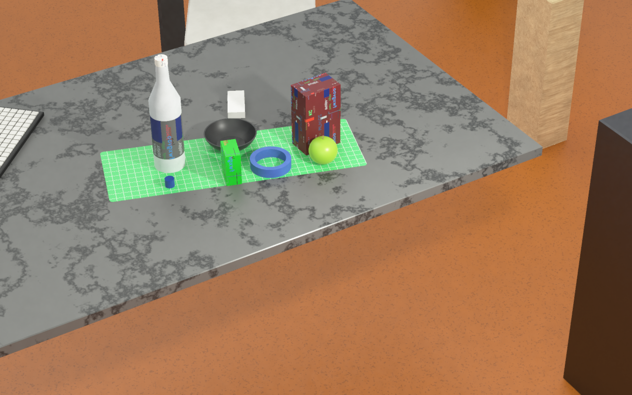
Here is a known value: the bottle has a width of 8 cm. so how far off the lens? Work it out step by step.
Real size ≈ 8.0 cm (as stated)
Endpoints: (150, 114), (181, 112)
Size in the image = √((181 − 150)² + (114 − 112)²) = 31 px
Focal length ≈ 1370 px
Distance = focal length × real size ÷ size in the image = 1370 × 8.0 ÷ 31 = 353.5 cm
